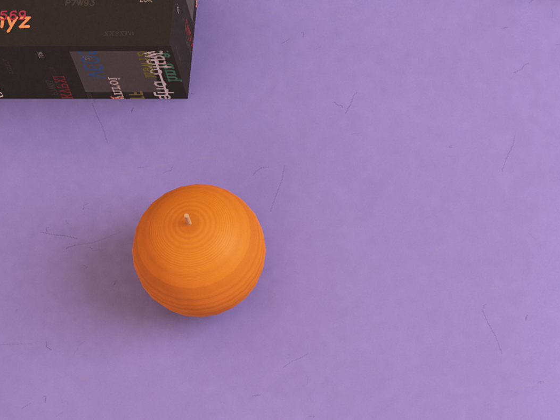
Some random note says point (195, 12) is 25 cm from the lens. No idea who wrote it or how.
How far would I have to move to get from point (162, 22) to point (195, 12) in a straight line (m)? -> 0.08 m.
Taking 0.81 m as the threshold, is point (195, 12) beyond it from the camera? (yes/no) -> Yes.
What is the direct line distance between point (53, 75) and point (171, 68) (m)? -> 0.07 m.
